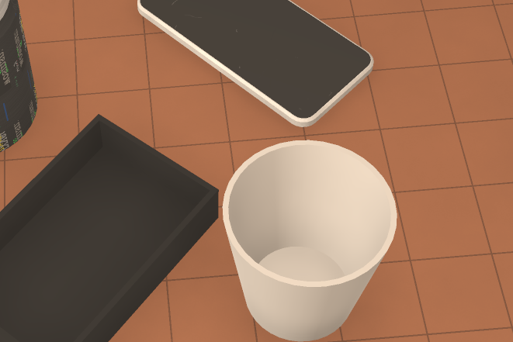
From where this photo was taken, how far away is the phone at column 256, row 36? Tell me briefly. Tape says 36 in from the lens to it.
36 in, as you mentioned.
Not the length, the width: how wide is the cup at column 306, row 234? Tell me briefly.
4 in wide.
